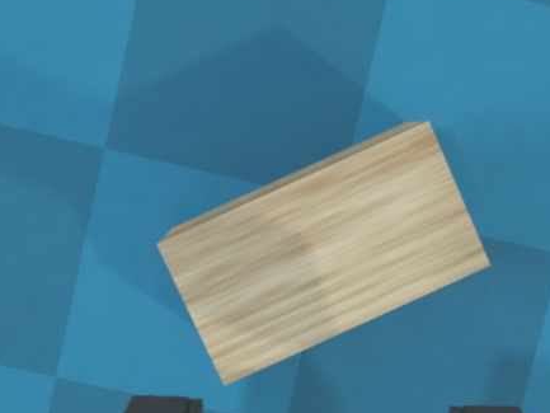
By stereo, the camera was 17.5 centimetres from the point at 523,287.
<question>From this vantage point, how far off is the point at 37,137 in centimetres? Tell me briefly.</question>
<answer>Depth: 17 centimetres.</answer>
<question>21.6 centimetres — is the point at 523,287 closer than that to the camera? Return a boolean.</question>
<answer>True</answer>
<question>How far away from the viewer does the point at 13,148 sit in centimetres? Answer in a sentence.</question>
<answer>The depth is 17.1 centimetres.</answer>
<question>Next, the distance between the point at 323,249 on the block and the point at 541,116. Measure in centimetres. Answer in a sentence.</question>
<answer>I get 6.3 centimetres.</answer>
